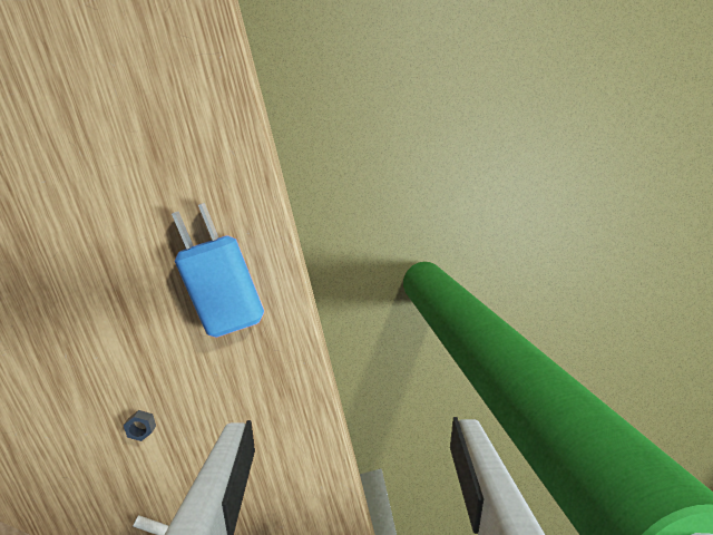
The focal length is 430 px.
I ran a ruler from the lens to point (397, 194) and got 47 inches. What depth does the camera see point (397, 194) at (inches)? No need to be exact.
47
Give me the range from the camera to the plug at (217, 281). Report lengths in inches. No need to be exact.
11
